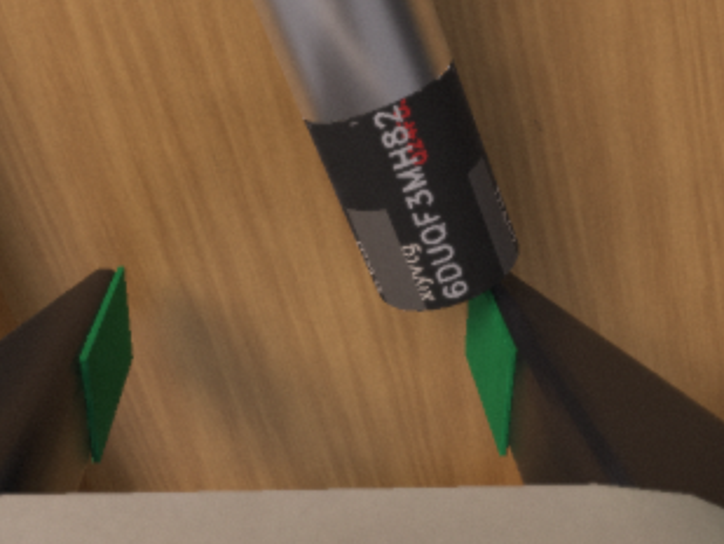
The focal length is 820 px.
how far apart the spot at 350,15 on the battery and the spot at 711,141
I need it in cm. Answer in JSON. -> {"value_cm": 6.3}
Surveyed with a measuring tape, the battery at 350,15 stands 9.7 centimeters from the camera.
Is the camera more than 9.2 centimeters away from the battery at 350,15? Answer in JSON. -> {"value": true}
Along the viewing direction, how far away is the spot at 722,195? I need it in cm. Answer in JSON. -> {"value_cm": 13.7}
